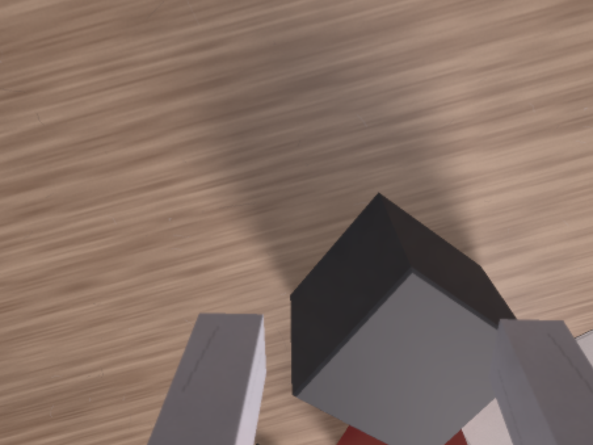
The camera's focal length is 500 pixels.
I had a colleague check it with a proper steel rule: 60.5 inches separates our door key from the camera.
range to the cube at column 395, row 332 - 5.6 inches
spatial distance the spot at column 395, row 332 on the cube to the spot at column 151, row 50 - 4.4 inches
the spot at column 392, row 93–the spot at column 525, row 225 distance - 3 inches
